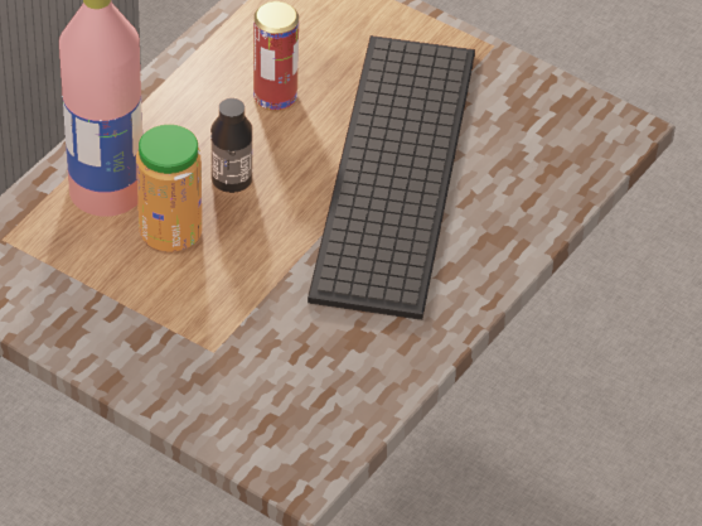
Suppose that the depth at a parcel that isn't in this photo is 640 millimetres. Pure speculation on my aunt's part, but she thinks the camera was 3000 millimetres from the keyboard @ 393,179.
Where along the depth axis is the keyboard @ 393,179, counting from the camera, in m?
3.11m

